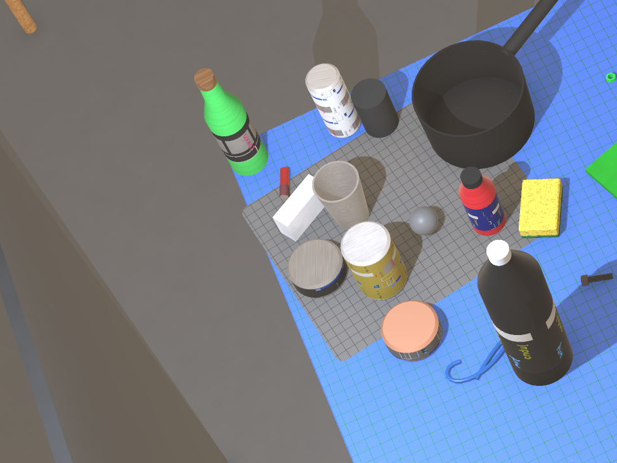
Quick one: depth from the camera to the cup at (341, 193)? 345cm
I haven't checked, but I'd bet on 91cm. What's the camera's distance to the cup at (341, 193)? 345cm
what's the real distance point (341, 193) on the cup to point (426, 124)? 17cm
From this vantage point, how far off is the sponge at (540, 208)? 335cm
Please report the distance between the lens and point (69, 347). 320cm
